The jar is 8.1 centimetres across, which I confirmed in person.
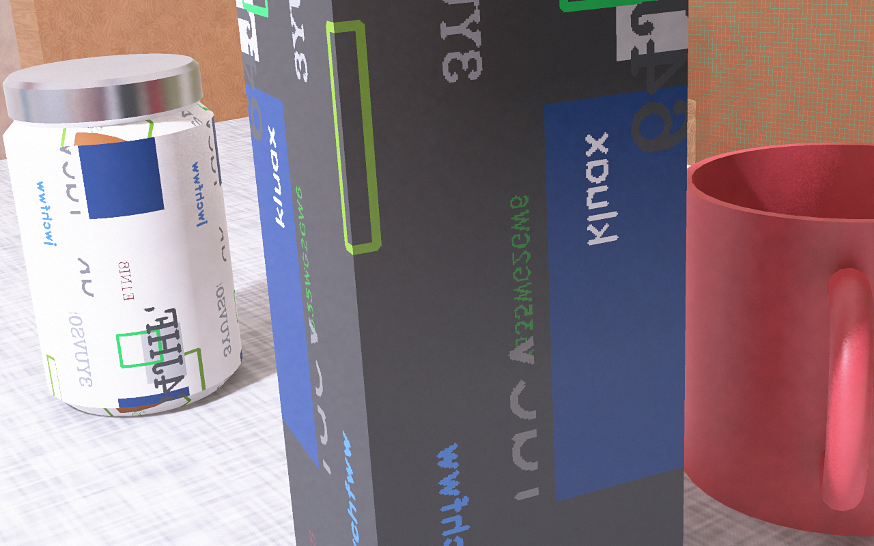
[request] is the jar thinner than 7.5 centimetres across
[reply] no
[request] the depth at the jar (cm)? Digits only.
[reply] 45.2
